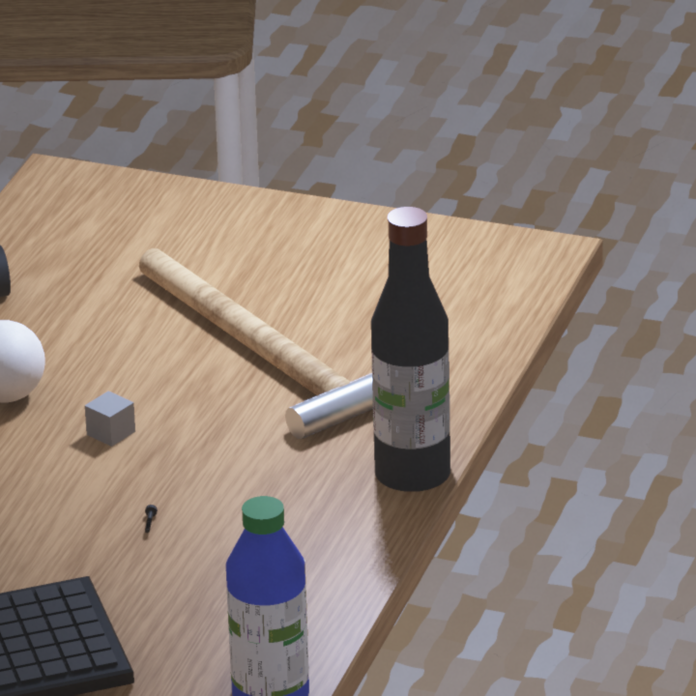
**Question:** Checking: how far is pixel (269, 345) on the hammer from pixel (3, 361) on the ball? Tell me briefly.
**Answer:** 0.7 feet

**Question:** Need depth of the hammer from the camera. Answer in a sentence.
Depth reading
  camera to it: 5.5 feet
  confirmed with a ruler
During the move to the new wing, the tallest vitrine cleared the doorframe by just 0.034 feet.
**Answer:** You said it's 5.5 feet.

